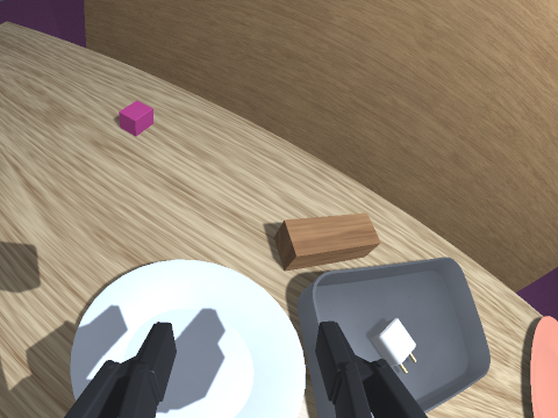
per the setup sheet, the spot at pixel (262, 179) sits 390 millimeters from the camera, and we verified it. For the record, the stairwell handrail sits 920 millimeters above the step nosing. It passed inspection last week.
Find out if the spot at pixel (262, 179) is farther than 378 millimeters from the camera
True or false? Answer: true
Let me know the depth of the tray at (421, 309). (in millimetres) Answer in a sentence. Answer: The z-distance from the camera to the tray at (421, 309) is 346 millimeters.
